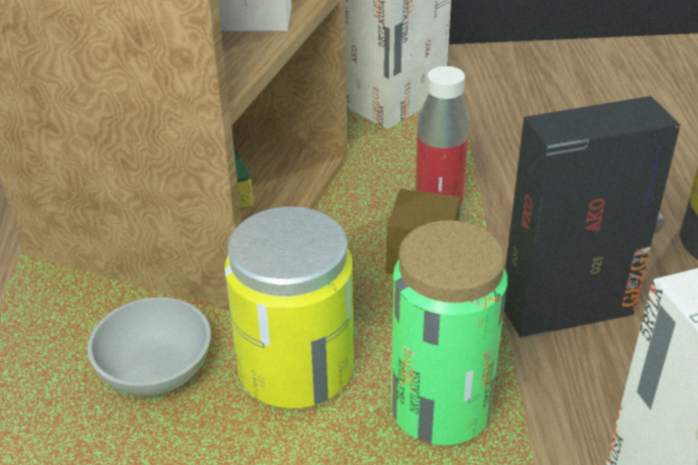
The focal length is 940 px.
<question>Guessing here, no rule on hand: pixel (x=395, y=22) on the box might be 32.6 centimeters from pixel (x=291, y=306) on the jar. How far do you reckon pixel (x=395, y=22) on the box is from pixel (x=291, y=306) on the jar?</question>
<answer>Looks like 38.7 centimeters.</answer>
